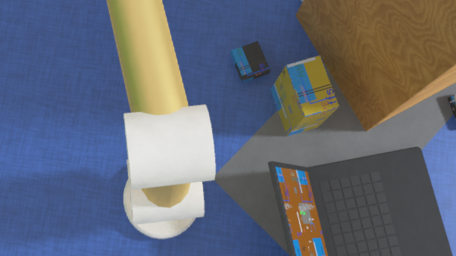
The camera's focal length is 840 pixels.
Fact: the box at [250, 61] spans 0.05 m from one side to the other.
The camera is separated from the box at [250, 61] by 1.37 m.
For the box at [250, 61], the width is 0.05 m.
